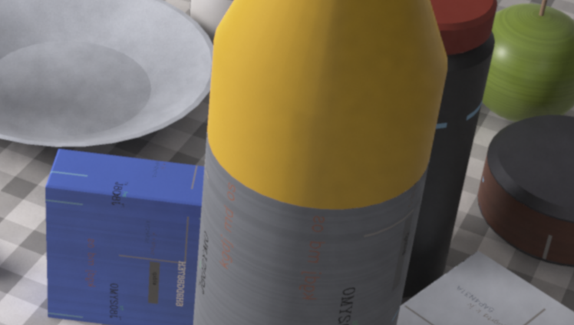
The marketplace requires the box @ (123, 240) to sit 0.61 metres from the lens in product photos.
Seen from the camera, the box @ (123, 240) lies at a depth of 0.556 metres.
